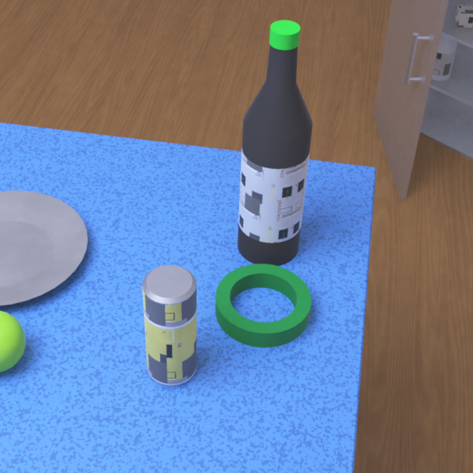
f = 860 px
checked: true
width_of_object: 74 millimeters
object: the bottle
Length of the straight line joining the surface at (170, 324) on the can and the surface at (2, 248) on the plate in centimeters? Straight line: 31.4 centimetres.
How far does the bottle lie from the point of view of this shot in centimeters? Depth: 93.2 centimetres.
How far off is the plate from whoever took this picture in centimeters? Depth: 106.5 centimetres.
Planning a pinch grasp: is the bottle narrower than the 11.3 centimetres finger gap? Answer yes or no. yes
